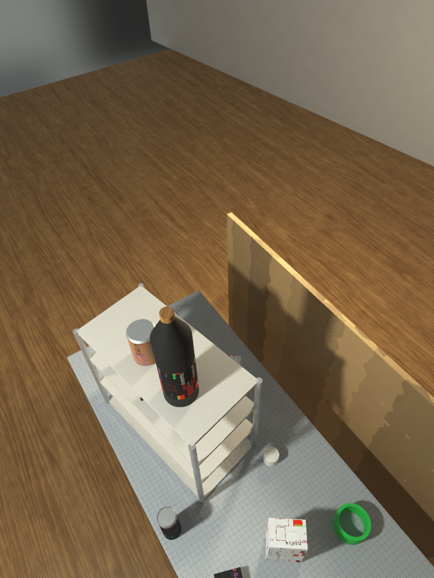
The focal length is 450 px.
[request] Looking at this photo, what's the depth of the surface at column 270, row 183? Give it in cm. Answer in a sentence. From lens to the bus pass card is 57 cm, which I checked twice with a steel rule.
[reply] The depth of the surface at column 270, row 183 is 340.2 cm.
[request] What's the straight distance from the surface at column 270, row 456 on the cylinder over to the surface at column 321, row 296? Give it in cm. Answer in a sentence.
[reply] Between the surface at column 270, row 456 on the cylinder and the surface at column 321, row 296, the distance is 51.3 cm.
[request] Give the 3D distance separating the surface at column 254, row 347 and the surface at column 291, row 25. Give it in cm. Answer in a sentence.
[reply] Taking depth into account, the surface at column 254, row 347 and the surface at column 291, row 25 are 308.4 cm apart.
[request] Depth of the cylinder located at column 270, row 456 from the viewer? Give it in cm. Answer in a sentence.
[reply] The range from the camera to the cylinder located at column 270, row 456 is 136.1 cm.
